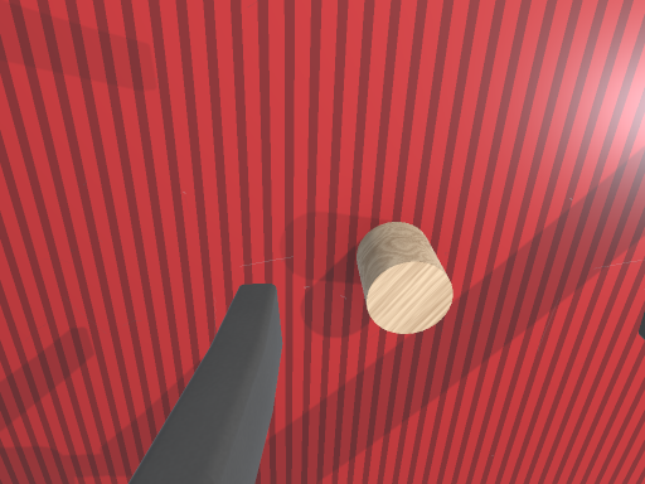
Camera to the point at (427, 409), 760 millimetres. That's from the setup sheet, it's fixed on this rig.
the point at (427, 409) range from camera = 760 millimetres
